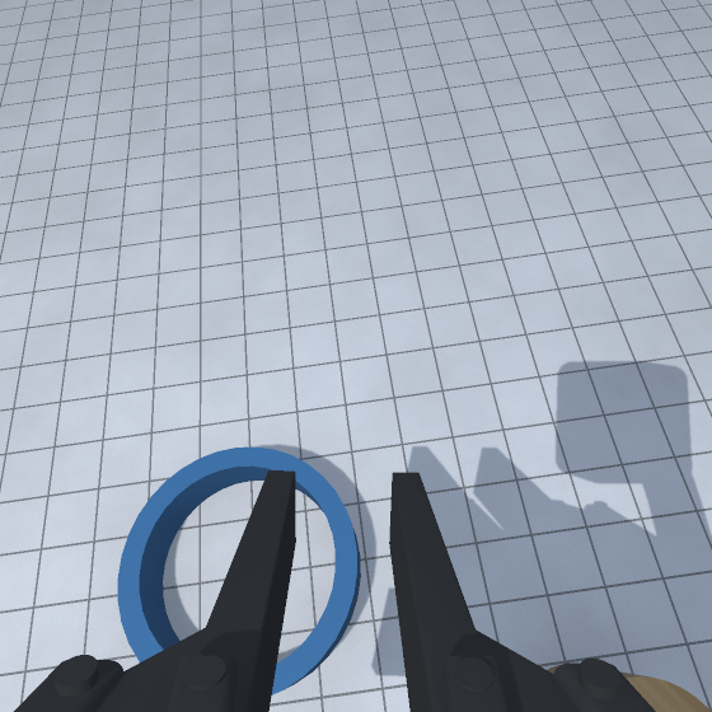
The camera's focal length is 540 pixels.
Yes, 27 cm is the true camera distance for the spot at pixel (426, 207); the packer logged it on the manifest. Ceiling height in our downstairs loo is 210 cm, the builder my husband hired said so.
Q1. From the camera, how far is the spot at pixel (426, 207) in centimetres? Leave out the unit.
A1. 27

